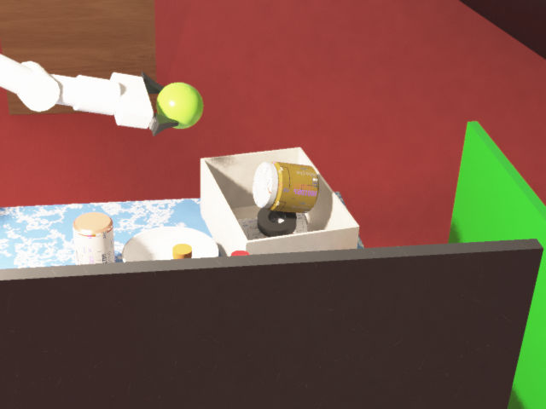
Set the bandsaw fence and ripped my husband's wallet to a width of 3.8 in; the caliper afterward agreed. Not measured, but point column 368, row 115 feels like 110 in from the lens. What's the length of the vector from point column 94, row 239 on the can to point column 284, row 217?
approx 14 in
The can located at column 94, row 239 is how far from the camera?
59.5 in or so.
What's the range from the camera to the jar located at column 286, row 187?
62.8 in or so.
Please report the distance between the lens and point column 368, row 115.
I'd estimate 166.8 in.
